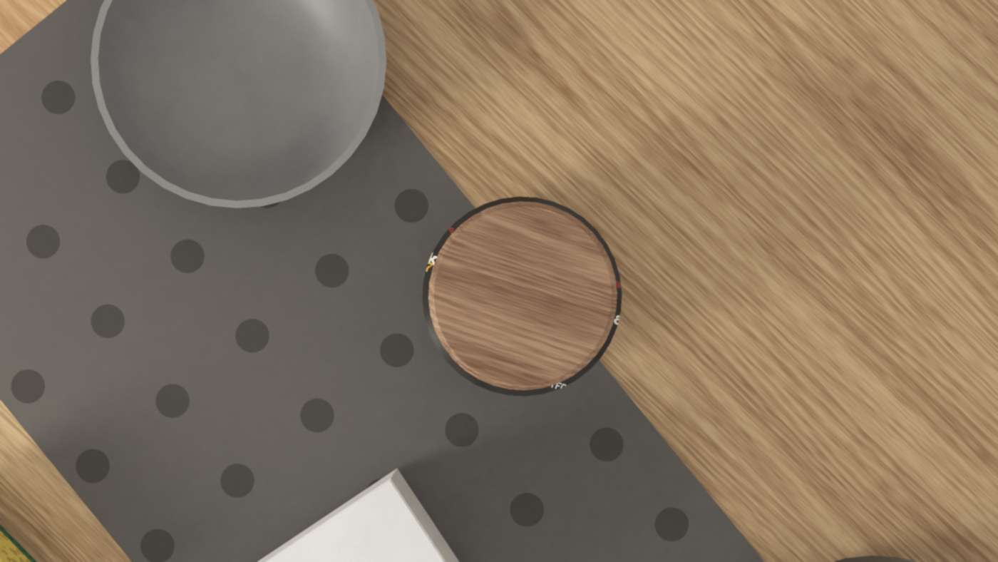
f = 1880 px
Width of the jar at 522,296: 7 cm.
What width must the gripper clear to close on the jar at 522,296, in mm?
70 mm
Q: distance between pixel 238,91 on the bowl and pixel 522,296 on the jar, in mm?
Approximately 192 mm
